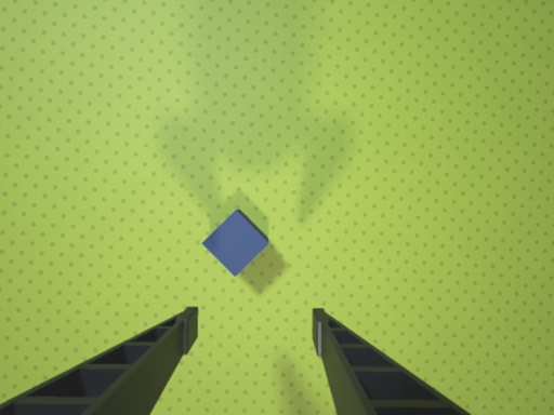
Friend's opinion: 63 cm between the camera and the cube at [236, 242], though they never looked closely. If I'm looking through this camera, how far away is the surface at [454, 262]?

The depth at the surface at [454, 262] is 26.4 cm.

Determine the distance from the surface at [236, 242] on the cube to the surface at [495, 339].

Going straight from the surface at [236, 242] on the cube to the surface at [495, 339] covers 27.6 cm.

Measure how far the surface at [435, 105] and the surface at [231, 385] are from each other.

From the surface at [435, 105] to the surface at [231, 385] it is 33.6 cm.

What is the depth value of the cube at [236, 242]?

The z-distance from the camera to the cube at [236, 242] is 21.5 cm.

